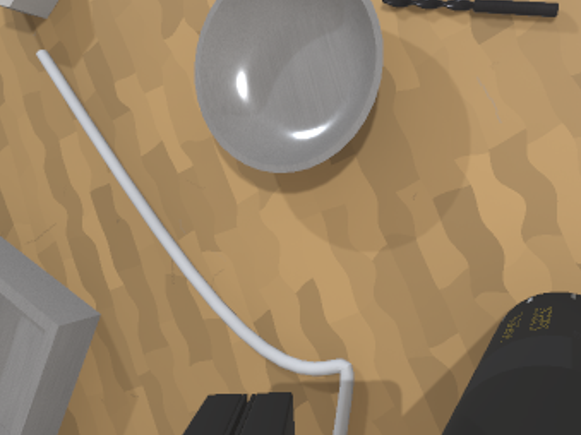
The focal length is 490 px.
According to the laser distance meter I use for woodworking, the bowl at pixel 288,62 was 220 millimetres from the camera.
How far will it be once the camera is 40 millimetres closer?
180 millimetres
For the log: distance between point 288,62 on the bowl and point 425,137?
Around 72 millimetres
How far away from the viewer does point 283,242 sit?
Around 232 millimetres
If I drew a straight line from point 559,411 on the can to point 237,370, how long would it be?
Around 188 millimetres
